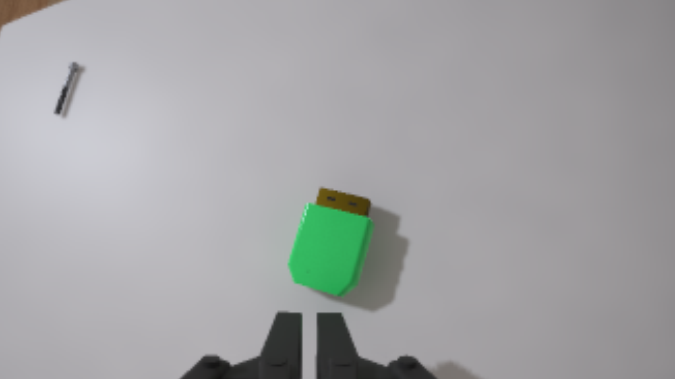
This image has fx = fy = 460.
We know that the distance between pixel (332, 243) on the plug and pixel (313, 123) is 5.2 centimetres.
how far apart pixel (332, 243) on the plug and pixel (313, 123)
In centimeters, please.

Straight line: 5.2 centimetres.

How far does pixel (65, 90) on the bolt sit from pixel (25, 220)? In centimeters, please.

7.2 centimetres

